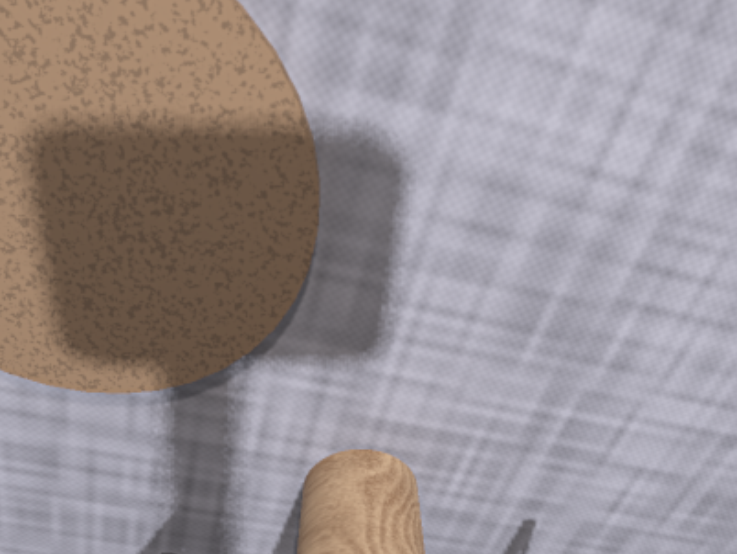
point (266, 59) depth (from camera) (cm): 9
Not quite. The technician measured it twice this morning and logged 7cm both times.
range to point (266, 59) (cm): 7
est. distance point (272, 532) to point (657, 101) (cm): 10
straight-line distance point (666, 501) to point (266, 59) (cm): 11
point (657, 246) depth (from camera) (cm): 9
